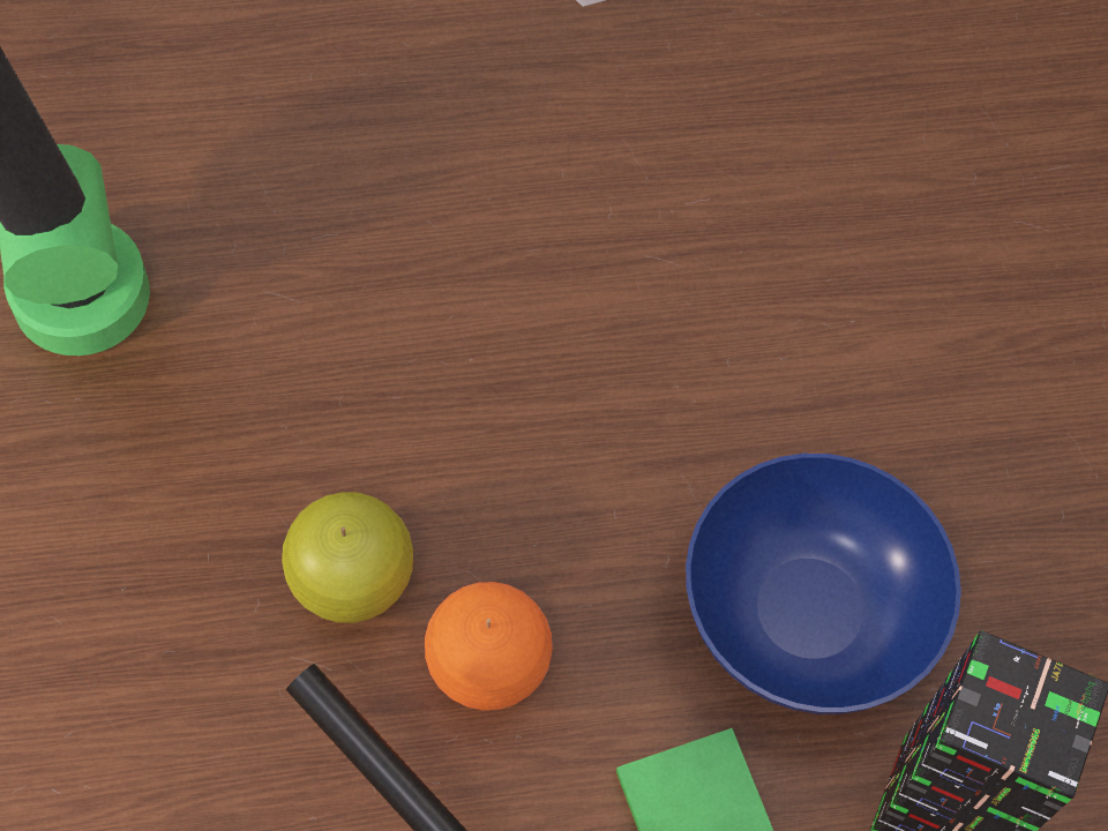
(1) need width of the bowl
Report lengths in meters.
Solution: Around 0.17 m
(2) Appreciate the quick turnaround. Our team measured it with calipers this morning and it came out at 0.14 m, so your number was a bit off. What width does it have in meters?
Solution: 0.14 m
